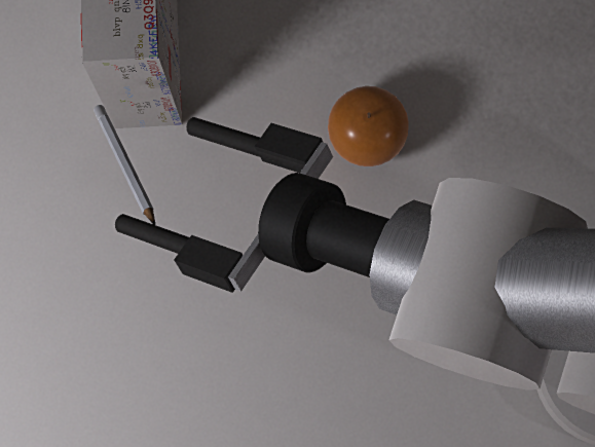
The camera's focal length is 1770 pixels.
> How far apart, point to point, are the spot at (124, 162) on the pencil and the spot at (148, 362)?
about 0.8 ft
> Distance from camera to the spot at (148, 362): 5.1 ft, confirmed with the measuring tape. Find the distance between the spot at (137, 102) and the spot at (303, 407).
about 1 ft
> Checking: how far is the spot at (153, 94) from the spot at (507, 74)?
about 1.1 ft
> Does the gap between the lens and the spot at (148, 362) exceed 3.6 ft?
yes
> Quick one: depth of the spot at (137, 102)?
about 5 ft
